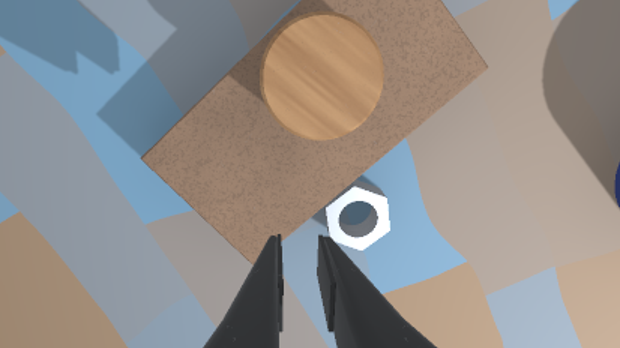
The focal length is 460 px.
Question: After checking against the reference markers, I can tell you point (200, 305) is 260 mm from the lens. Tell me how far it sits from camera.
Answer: 260 mm

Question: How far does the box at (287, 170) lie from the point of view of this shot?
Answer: 216 mm

